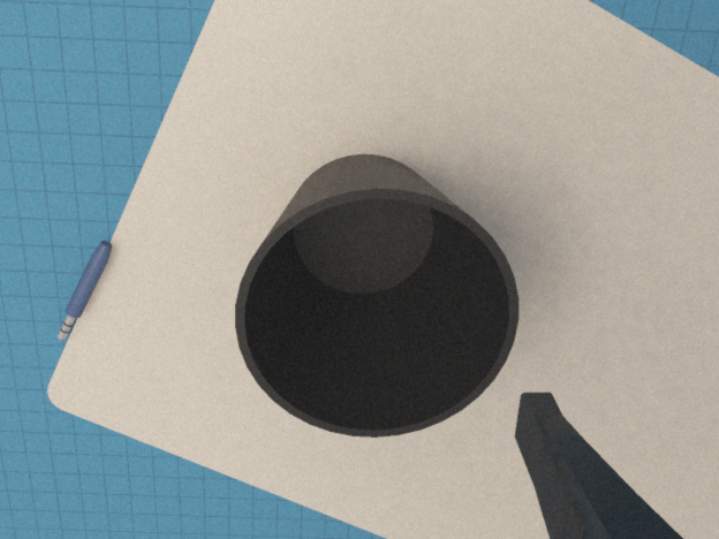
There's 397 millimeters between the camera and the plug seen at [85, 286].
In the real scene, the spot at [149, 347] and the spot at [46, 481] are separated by 124 millimeters, point to point.
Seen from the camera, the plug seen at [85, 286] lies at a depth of 397 millimeters.
